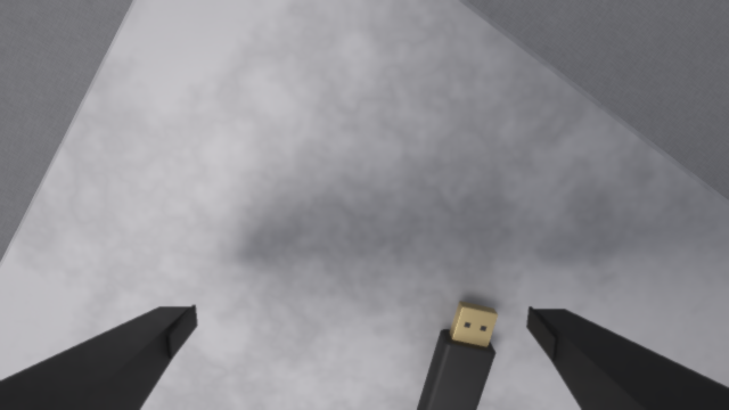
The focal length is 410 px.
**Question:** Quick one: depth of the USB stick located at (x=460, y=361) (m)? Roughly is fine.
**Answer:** 0.13

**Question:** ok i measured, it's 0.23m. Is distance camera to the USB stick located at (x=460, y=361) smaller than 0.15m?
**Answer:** Nope

